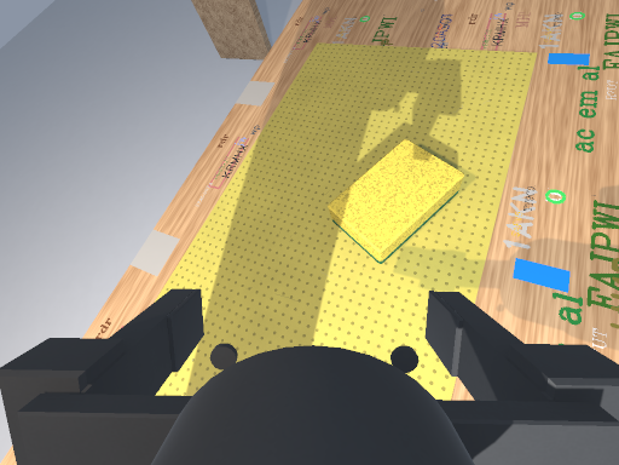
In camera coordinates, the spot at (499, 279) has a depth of 253 millimeters.
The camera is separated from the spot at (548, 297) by 238 millimeters.
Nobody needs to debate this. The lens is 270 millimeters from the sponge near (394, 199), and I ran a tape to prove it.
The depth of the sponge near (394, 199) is 270 millimeters.
